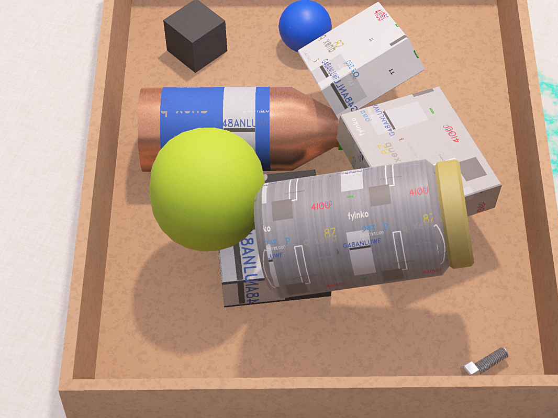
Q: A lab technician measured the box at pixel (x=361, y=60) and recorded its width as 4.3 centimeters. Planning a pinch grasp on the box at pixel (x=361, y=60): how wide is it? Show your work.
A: Actual size = 4.3 cm (from the question)
So the width is 4.3 cm.
